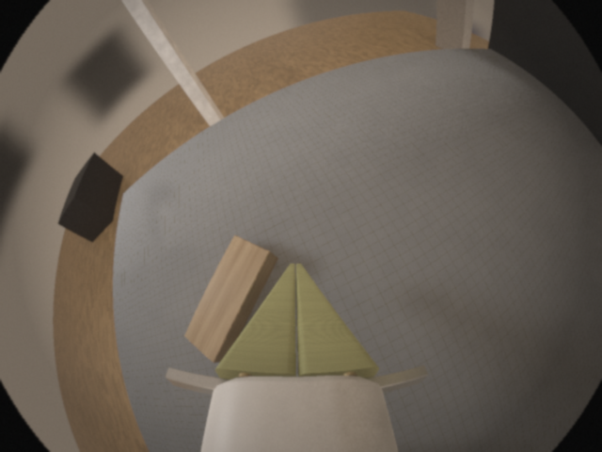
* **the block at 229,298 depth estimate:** 0.169 m
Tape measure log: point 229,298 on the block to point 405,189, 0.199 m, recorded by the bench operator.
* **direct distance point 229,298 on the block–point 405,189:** 0.199 m
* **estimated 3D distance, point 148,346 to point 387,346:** 0.283 m
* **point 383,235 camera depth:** 0.182 m
